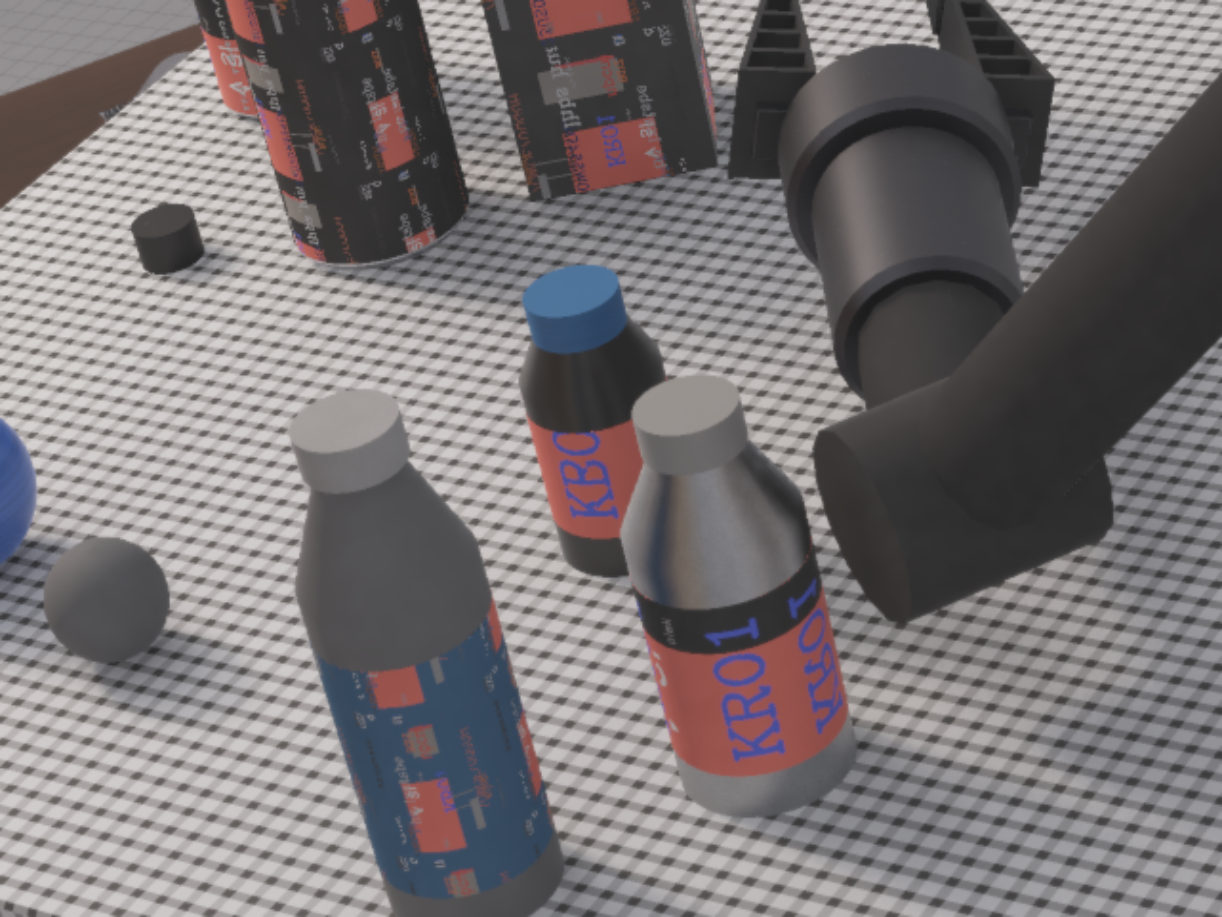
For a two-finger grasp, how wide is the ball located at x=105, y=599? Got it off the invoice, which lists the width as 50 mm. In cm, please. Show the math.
True size = 5.0 cm, as given
Answer: 5.0 cm
